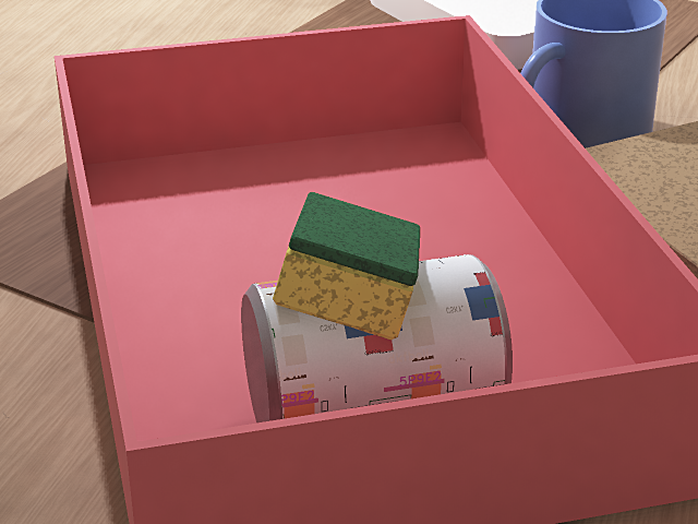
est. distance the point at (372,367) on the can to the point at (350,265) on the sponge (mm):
45
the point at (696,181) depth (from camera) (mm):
800
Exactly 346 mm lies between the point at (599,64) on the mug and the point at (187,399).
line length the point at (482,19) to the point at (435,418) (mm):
582
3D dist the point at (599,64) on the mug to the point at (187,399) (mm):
346
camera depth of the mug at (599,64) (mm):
856
